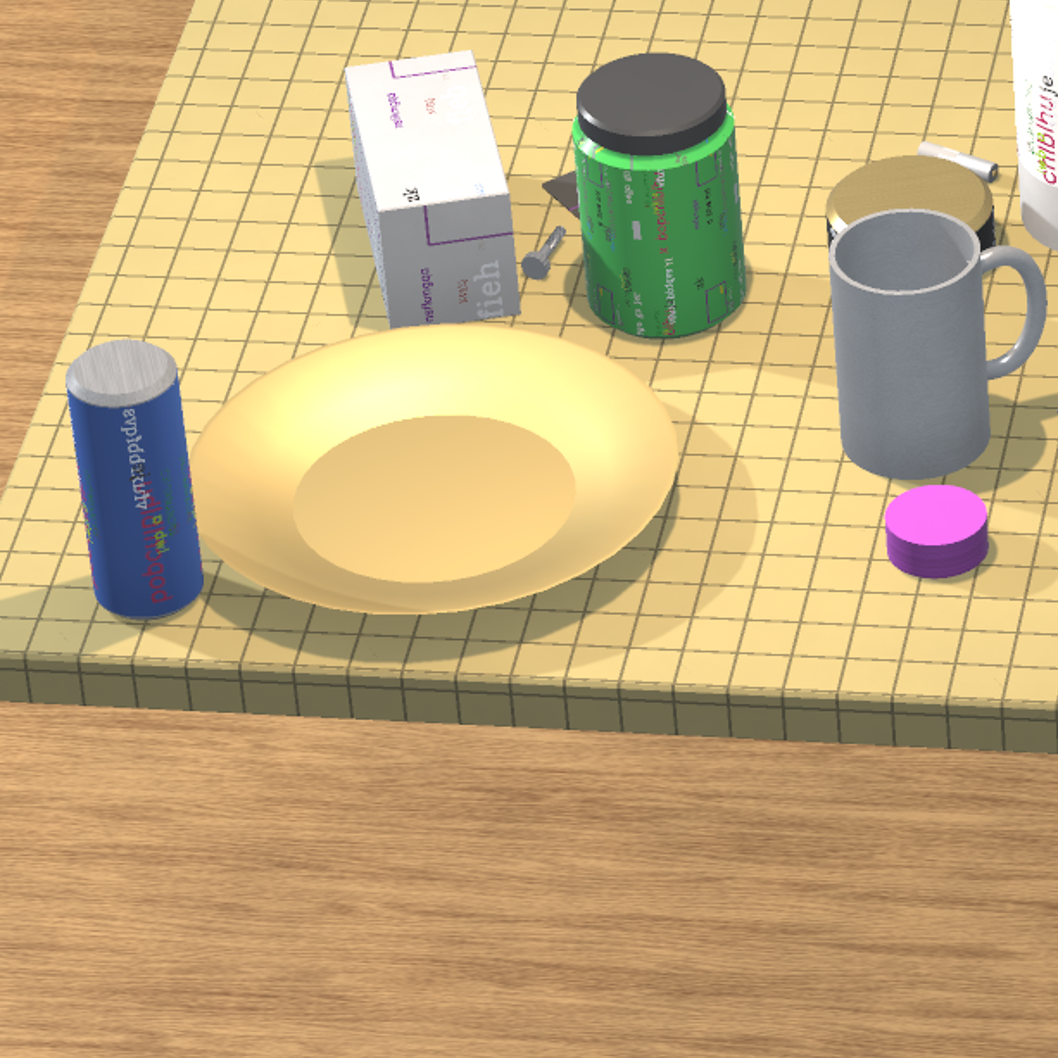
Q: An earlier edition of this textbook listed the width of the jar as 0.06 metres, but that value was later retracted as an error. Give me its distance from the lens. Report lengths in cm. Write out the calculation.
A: Physical size ≈ 7.9 cm
Opposite edges: (579, 202), (738, 189)
Size in the image = sqrt((738 - 579)^2 + (202 - 189)^2) = 160 px
Focal length ≈ 8310 px
Distance = focal length * physical size / size in the image = 8310 * 7.9 / 160 = 410.3 cm
